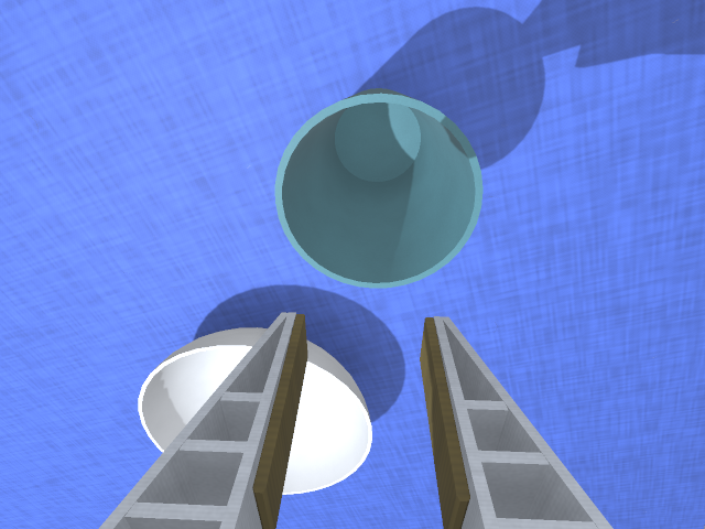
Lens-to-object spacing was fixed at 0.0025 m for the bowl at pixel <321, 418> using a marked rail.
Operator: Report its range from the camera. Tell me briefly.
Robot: I think there's been a mix-up: it looks like 0.38 m, not 0.0025 m.
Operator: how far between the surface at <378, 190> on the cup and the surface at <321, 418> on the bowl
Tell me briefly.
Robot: Approximately 0.236 m.
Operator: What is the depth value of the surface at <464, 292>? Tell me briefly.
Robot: I'd say 0.311 m.
